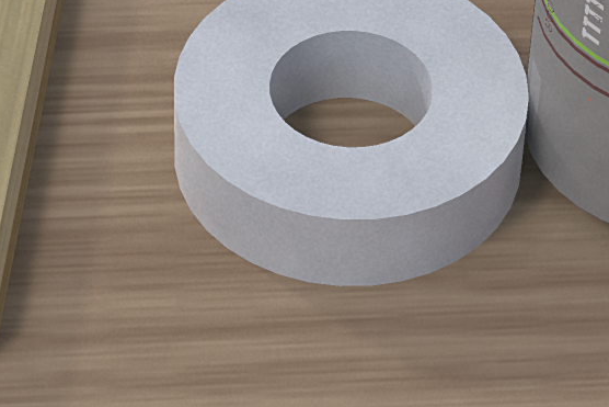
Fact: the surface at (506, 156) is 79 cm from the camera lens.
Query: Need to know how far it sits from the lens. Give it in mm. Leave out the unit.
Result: 790
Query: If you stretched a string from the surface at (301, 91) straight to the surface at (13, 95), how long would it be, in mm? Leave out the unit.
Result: 78
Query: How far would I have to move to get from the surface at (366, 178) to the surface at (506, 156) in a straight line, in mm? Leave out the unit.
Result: 37
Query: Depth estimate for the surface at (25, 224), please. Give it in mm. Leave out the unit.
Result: 805
